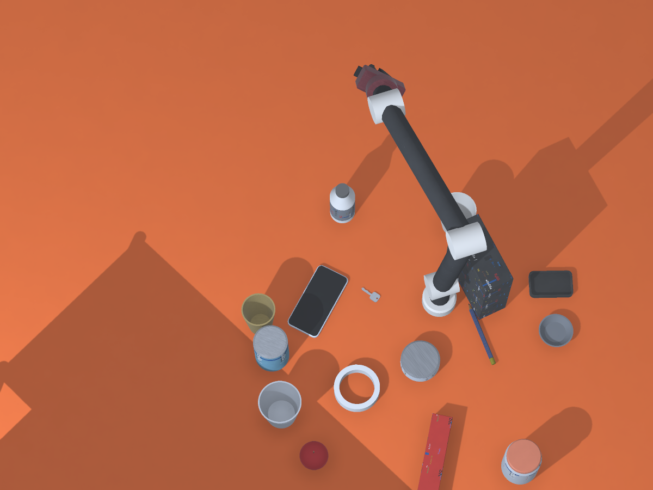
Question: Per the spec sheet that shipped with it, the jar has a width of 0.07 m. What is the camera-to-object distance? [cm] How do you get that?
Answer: Physical size = 7.0 cm (given)
Edges: (505, 453), (537, 469)
Apparent size = √((537 - 505)² + (469 - 453)²) = 36 px
Focal length ≈ 1740 px
Distance = focal length × physical size / apparent size = 1740 × 7.0 / 36 = 338.3 cm
